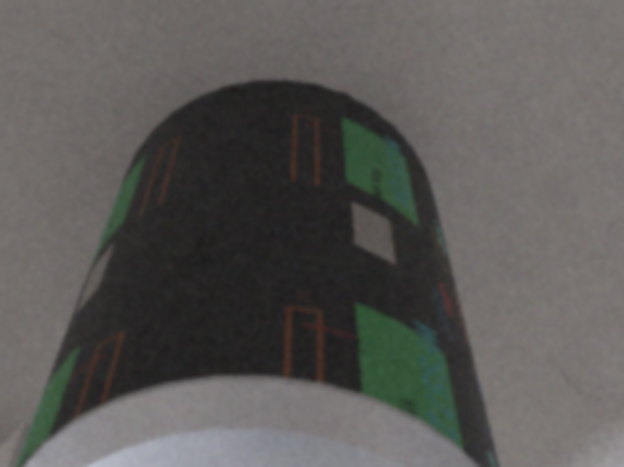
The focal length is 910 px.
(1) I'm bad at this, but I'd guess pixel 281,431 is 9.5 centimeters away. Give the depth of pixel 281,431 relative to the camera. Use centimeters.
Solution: Depth: 10.5 centimeters.
